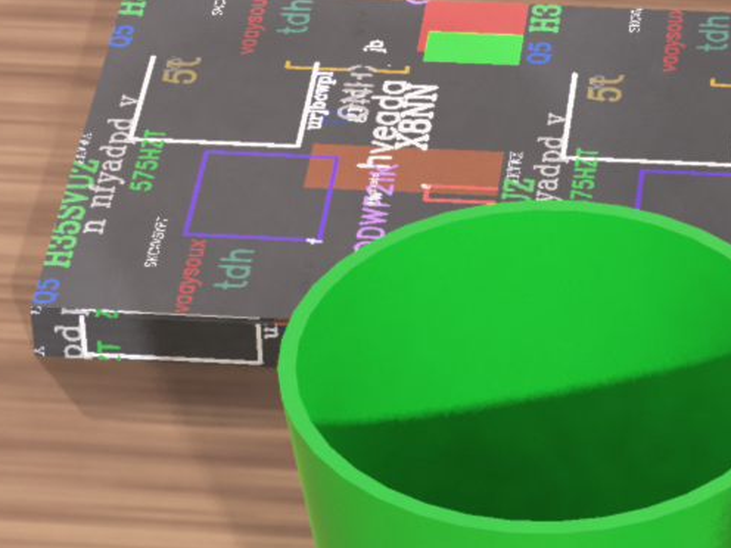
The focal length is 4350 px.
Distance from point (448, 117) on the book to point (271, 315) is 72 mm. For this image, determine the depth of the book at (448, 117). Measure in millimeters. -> 869 mm
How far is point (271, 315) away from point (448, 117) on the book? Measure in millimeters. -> 72 mm
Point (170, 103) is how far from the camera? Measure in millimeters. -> 876 mm
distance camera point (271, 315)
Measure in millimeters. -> 820 mm
